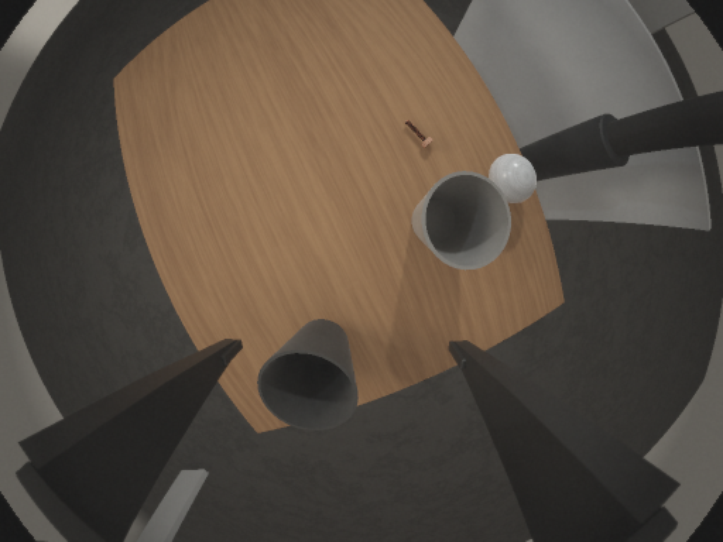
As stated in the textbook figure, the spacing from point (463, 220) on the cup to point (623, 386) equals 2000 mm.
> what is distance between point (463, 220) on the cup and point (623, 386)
2000 mm
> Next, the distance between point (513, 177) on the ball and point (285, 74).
252 mm
